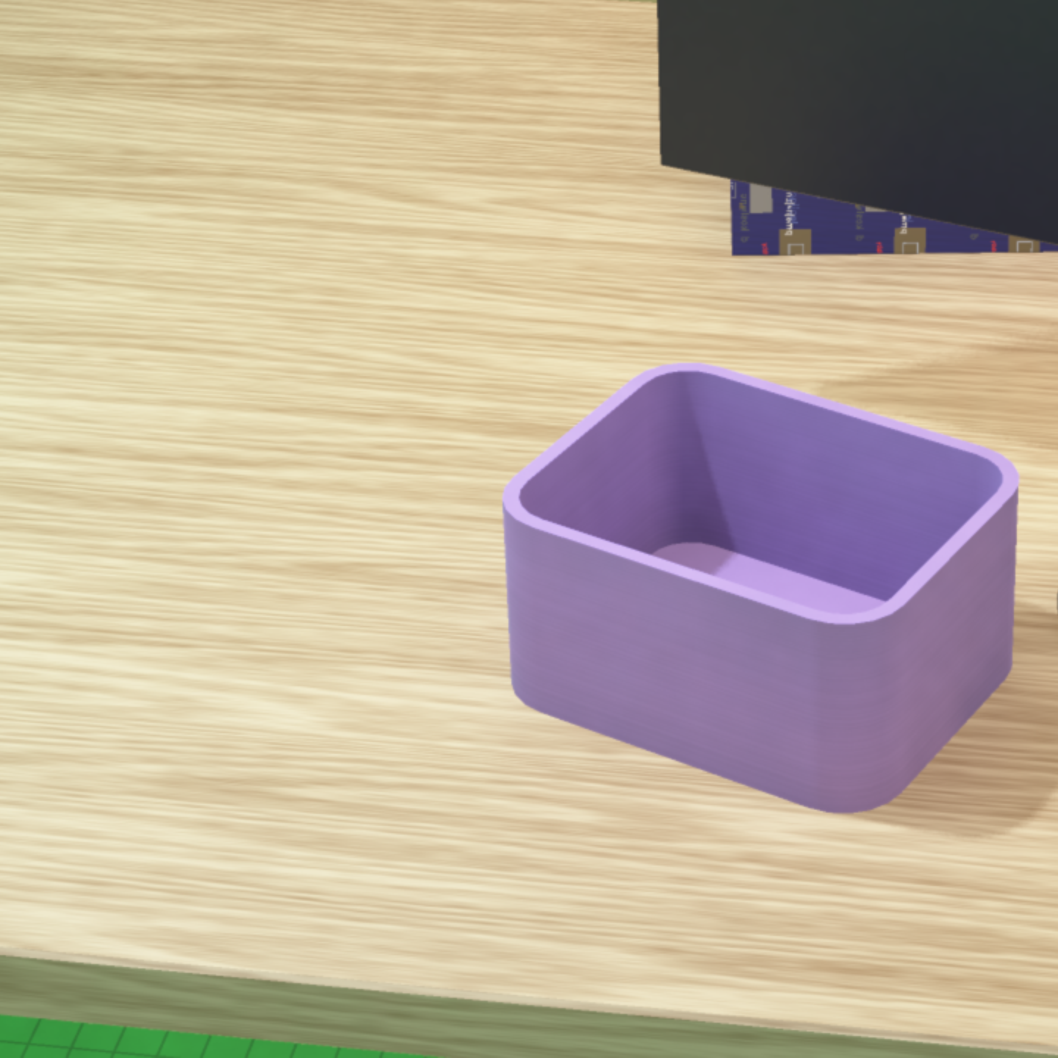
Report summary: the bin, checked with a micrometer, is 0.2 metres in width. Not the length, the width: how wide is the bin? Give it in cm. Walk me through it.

Real size = 20.0 cm (from the question)
There's nothing to calculate: the width is 20.0 cm.
